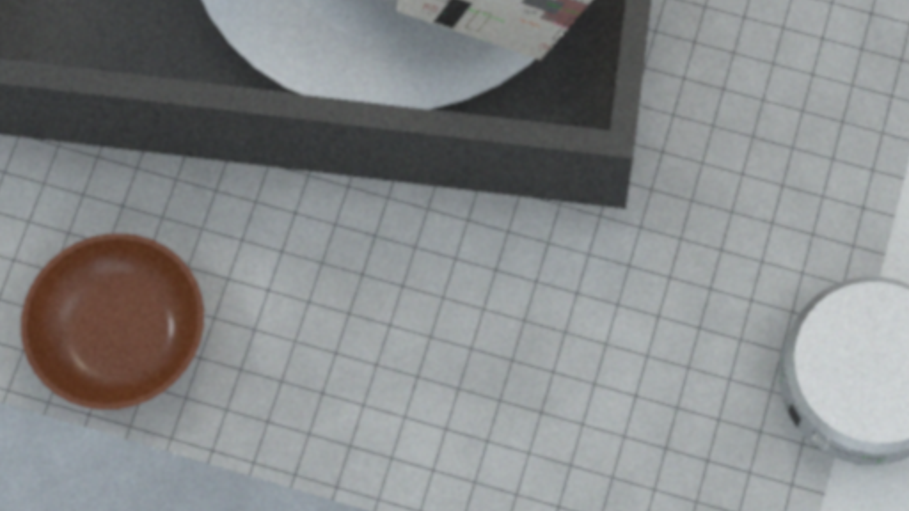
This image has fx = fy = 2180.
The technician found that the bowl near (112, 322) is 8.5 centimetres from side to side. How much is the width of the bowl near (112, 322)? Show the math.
Real size = 8.5 cm (from the question)
There's nothing to calculate: the width is 8.5 cm.
